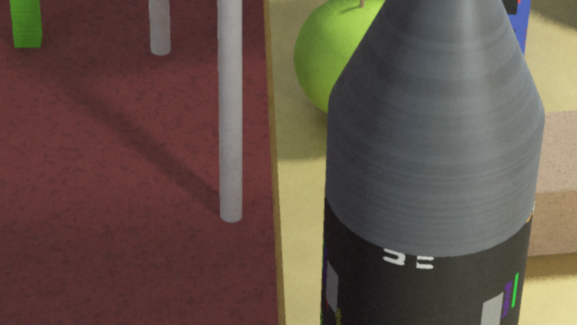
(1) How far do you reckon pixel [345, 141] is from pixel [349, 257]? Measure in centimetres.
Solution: approximately 4.9 cm
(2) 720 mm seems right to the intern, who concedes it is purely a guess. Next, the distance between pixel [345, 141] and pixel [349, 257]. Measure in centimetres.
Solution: approximately 4.9 cm
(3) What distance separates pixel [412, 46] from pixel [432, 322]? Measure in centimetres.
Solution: approximately 10.7 cm
